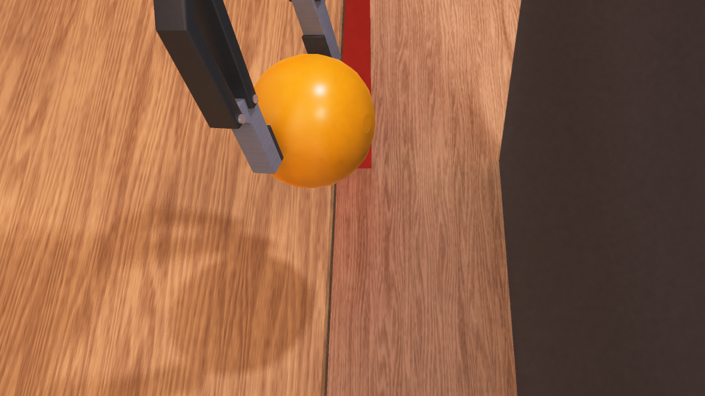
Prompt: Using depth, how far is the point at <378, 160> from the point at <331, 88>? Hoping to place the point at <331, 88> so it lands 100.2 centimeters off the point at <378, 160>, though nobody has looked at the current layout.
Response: 128.1 centimeters.

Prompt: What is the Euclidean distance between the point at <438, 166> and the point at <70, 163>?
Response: 111.7 centimeters.

